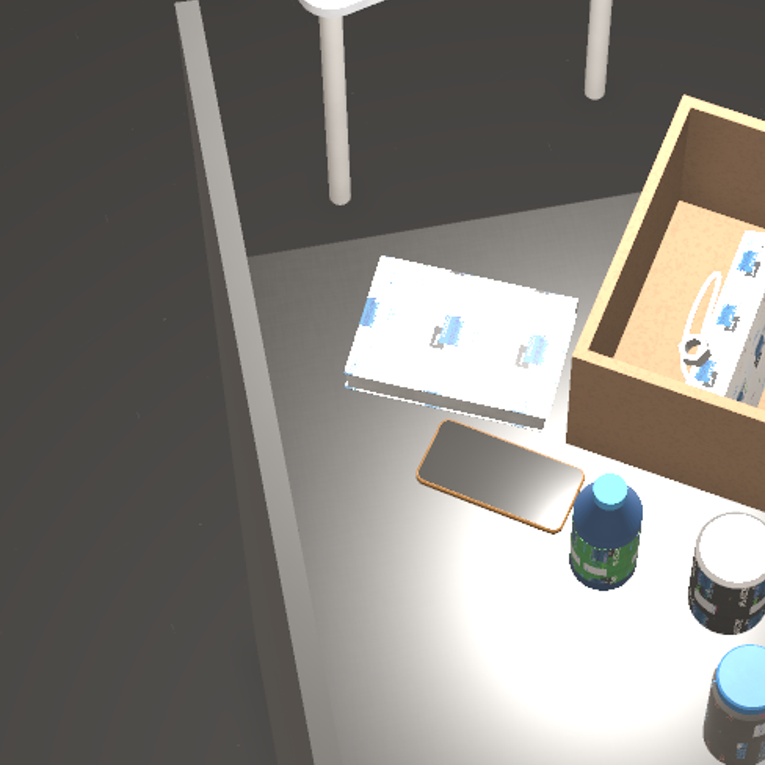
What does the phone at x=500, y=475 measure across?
0.07m
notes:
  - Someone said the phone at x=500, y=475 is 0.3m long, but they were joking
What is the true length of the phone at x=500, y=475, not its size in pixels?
0.15m
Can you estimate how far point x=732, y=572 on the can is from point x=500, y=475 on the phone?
0.27m
